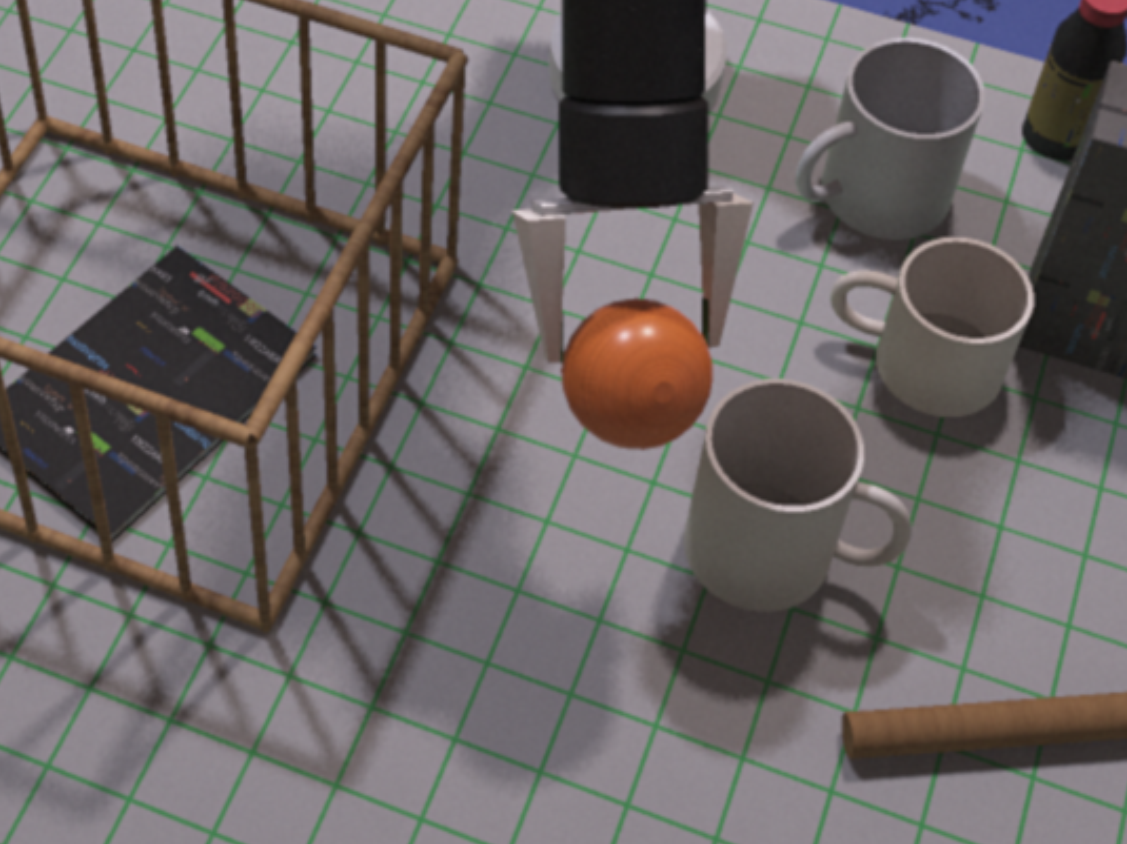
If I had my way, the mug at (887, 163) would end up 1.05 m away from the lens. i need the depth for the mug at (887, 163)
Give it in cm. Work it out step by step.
Real span ~ 13.0 cm
Edges: (853, 227), (943, 47)
Span in pixels = sqrt((943 - 853)**2 + (227 - 47)**2) = 201 px
Focal length ~ 2130 px
Depth = focal length * real span / span in pixels = 2130 * 13.0 / 201 = 137.8 cm
